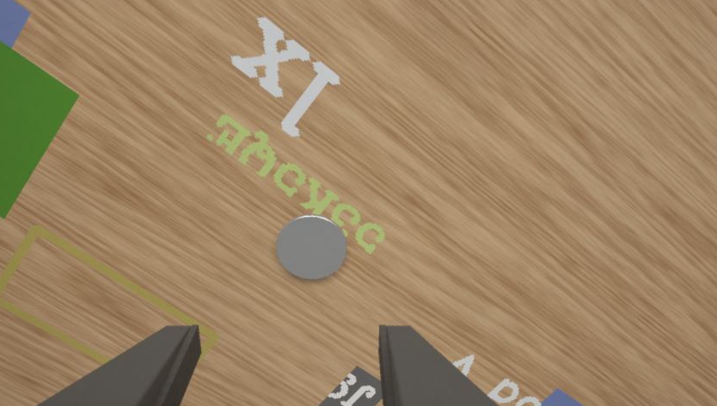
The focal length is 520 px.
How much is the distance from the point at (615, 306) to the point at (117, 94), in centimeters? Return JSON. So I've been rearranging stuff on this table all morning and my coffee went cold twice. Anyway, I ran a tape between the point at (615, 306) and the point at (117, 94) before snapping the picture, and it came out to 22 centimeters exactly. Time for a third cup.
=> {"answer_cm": 22}
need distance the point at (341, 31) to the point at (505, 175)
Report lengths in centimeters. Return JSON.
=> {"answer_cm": 8.3}
